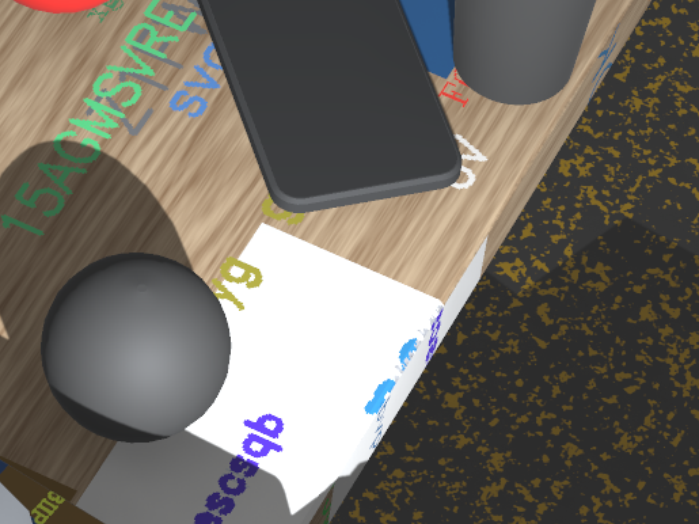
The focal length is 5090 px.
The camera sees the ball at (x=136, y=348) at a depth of 1.75 m.
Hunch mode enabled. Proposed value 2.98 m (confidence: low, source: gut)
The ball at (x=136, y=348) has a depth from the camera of 1.75 m.
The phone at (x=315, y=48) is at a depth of 1.91 m.
